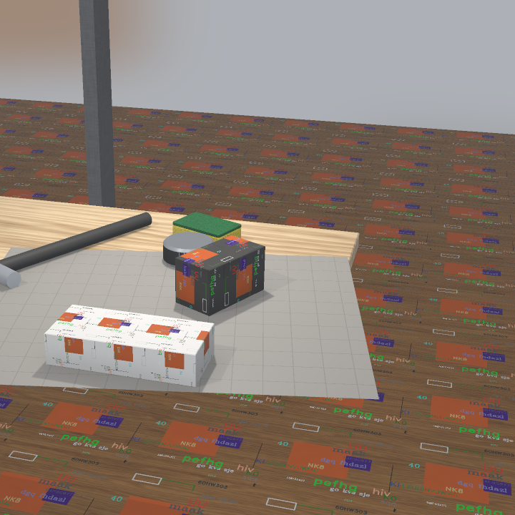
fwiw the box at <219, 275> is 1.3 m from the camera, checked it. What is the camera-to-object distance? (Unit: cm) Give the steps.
Distance ~ 130.0 cm, as given
There's nothing to calculate: the depth is 130.0 cm.
